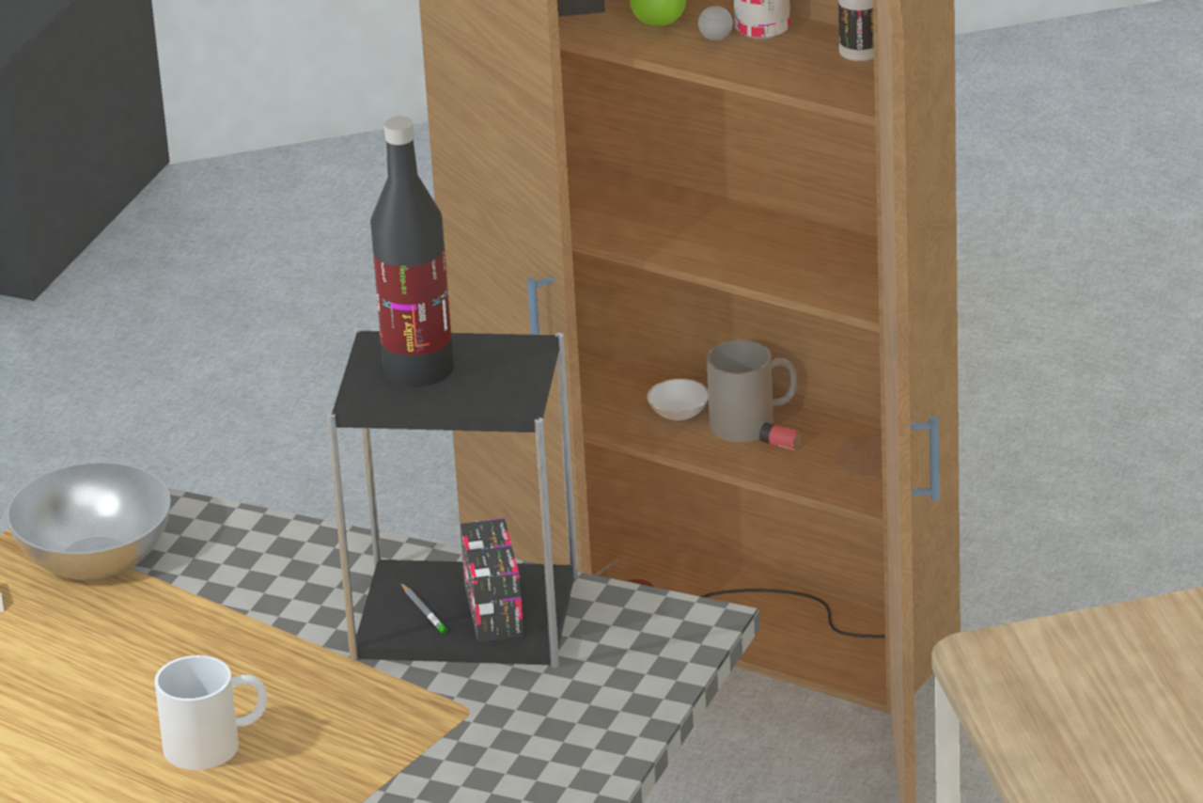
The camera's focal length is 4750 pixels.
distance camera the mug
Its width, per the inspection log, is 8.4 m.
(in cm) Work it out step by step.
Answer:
8.4 m can't be right, so I'll go by the picture.
Actual span ≈ 12.0 cm
Endpoints: (159, 717), (266, 704)
Span in pixels = √((266 − 159)² + (717 − 704)²) = 108 px
Distance = focal length × actual span / span in pixels = 4750 × 12.0 / 108 = 527.8 cm
